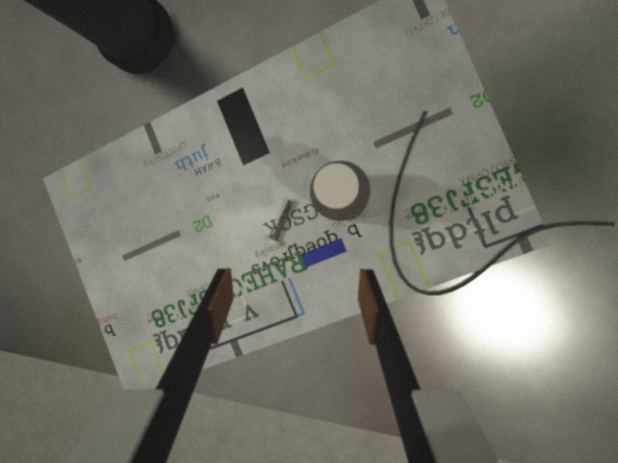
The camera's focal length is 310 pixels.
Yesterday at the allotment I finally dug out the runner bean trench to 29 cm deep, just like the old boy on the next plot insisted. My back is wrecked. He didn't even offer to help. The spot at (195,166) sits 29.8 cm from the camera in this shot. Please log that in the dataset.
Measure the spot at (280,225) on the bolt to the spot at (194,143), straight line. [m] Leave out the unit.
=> 0.117
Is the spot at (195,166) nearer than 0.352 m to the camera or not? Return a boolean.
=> true
